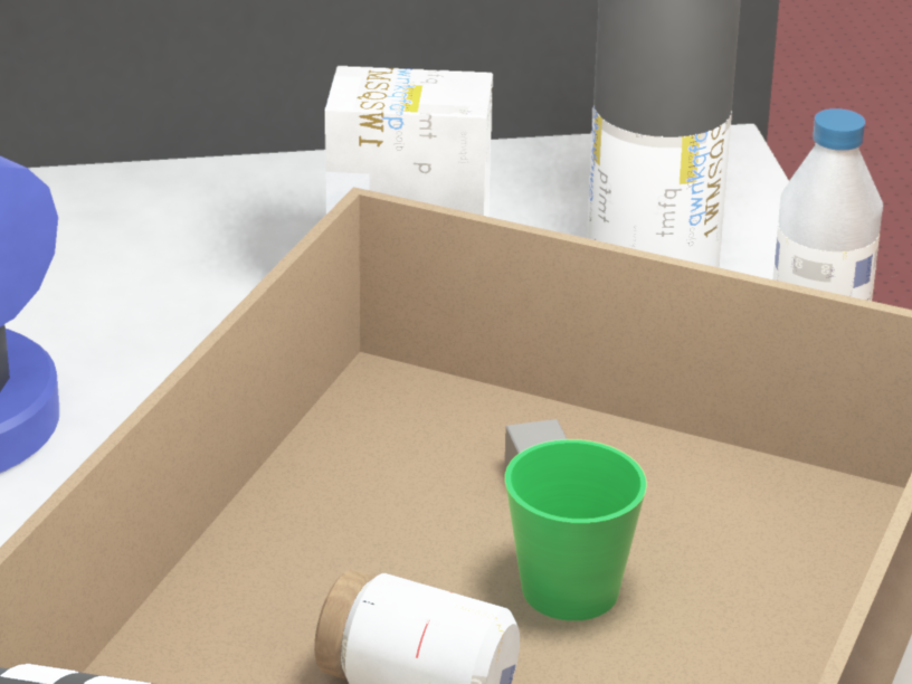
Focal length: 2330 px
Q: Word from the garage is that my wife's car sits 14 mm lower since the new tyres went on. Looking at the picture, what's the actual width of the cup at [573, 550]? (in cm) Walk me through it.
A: Distance ~ 125.4 cm
Edges: (511, 514), (630, 544)
Size in pixels = sqrt((630 - 511)**2 + (544 - 514)**2) = 123 px
True size = distance * size in pixels / focal length = 125.4 * 123 / 2330 = 6.6 cm
